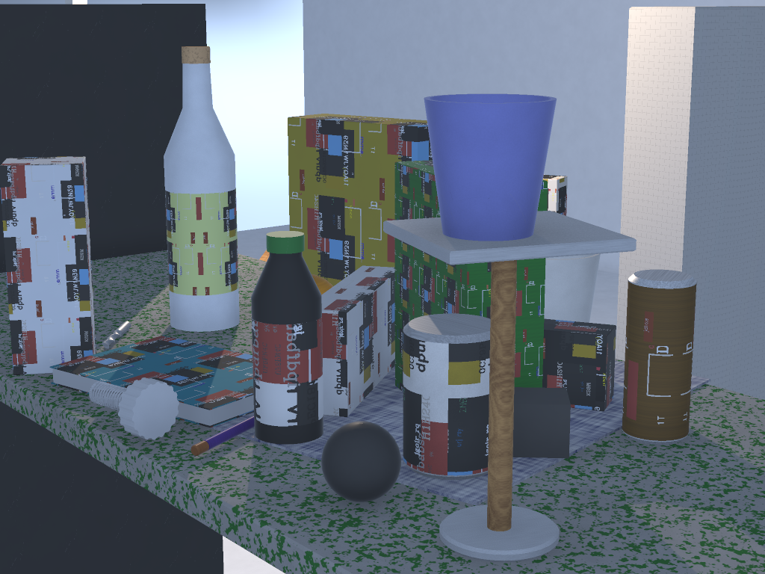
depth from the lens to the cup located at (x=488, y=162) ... 73.3 cm.
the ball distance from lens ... 86.6 cm.
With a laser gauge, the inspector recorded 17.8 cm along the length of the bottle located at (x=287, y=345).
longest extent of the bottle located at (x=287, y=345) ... 17.8 cm.
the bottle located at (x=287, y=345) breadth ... 5.8 cm.
